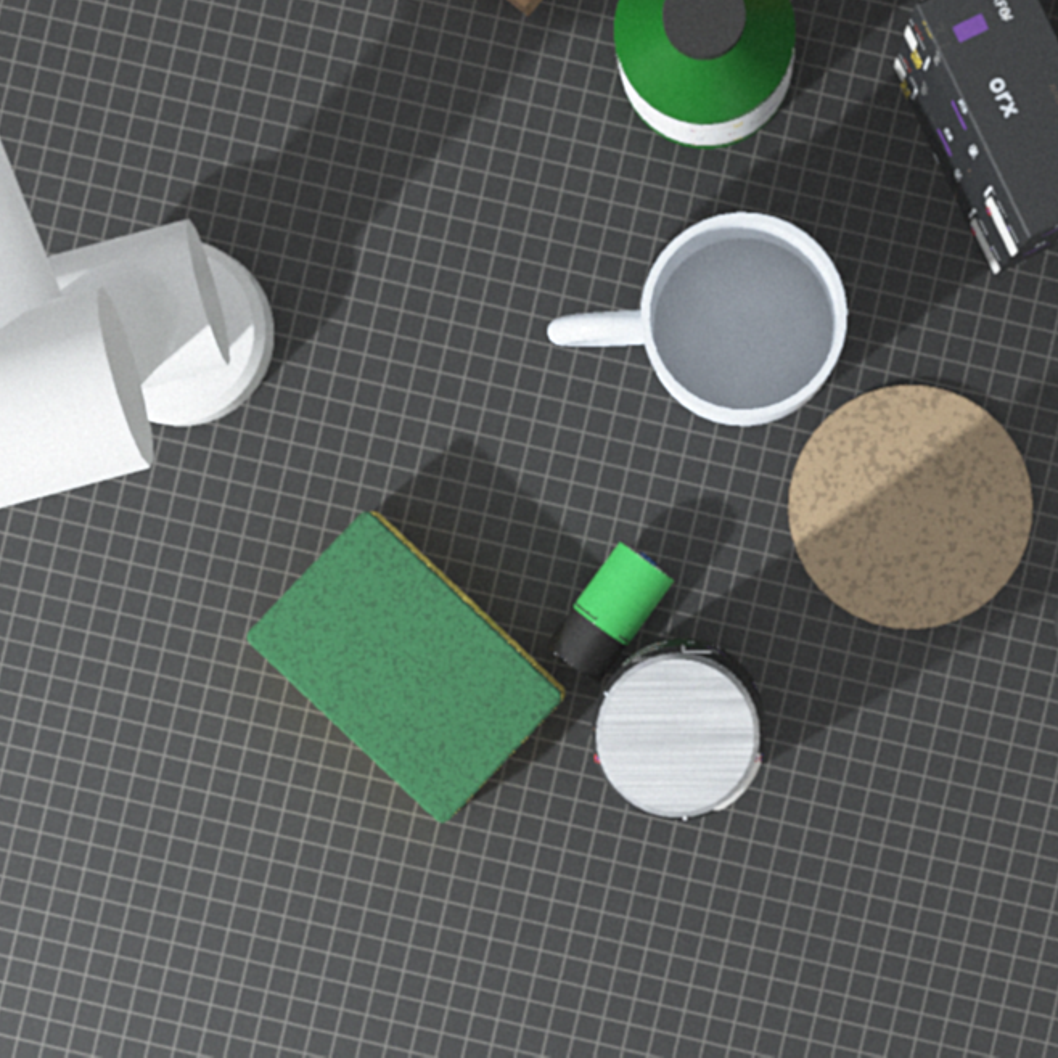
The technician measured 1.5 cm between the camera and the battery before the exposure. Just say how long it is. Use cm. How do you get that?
1.5 cm can't be right, so I'll go by the picture.
Distance ≈ 146.7 cm
Edges: (571, 665), (649, 558)
Apparent size = √((649 - 571)² + (665 - 558)²) = 132 px
Focal length ≈ 3770 px
True size = distance × apparent size / focal length = 146.7 × 132 / 3770 = 5.1 cm
